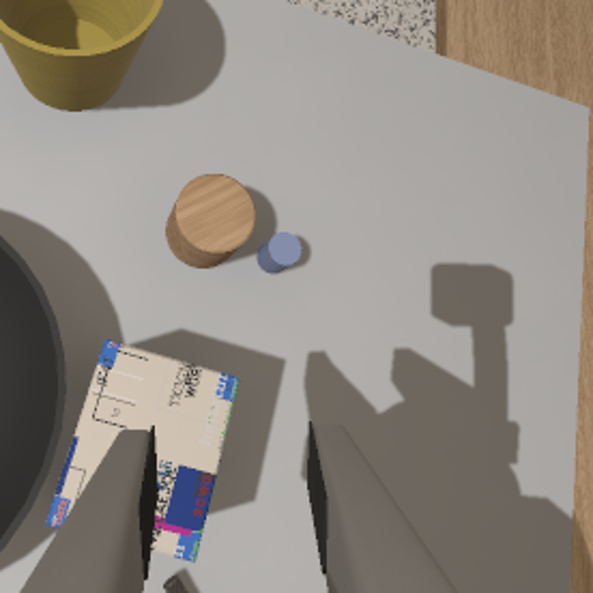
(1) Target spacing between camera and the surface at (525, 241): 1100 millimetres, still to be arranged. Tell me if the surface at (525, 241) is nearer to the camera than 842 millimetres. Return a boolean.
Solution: True
